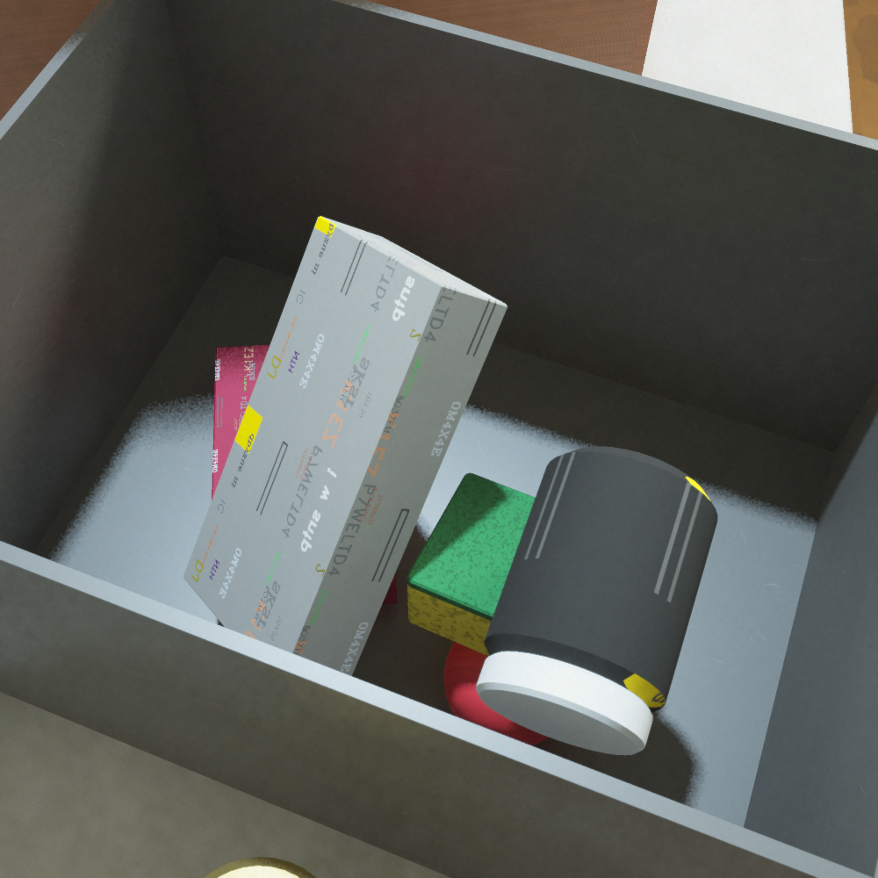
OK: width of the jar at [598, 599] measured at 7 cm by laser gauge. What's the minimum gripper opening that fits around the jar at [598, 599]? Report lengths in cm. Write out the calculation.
Actual size = 7.0 cm, as given
There's nothing to calculate: the width is 7.0 cm.
